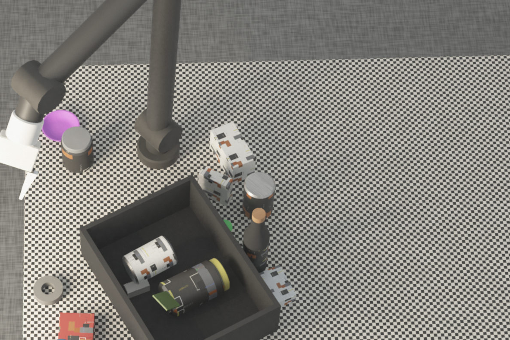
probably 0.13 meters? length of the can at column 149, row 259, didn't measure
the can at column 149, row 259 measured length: 0.12 meters
